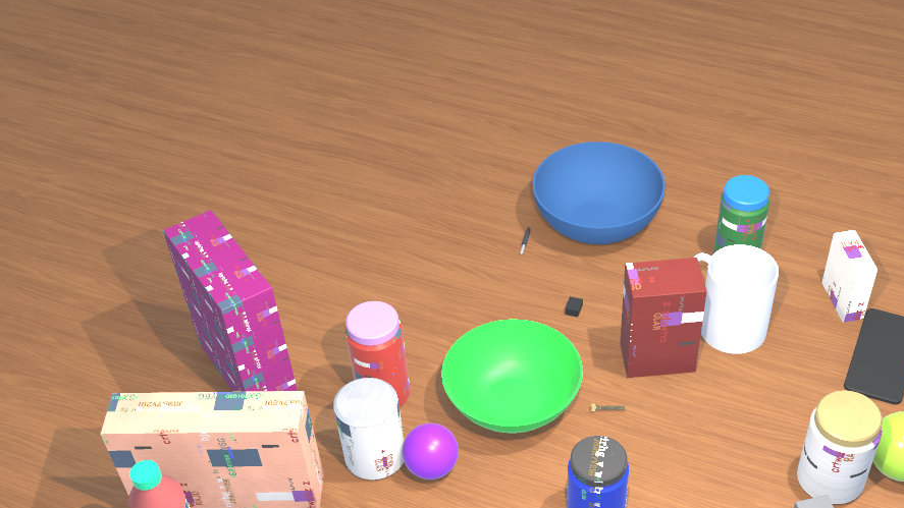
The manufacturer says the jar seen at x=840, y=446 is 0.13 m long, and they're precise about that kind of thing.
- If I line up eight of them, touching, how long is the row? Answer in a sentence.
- That comes to 1.04 m.
